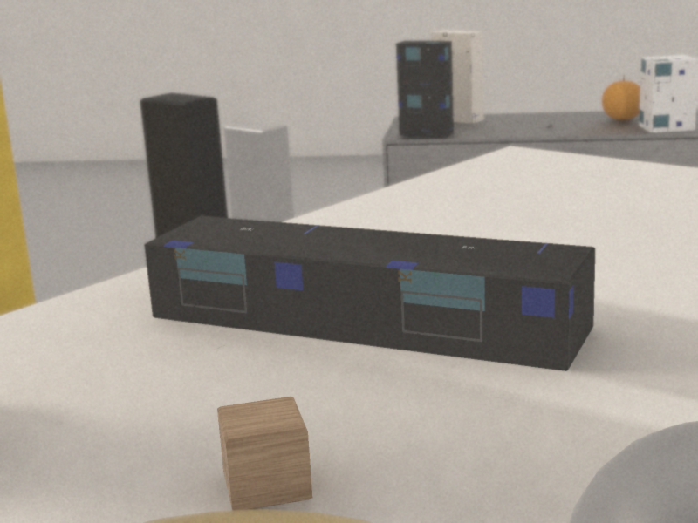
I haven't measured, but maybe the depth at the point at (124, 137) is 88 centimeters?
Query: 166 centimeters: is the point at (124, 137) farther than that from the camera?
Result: Yes
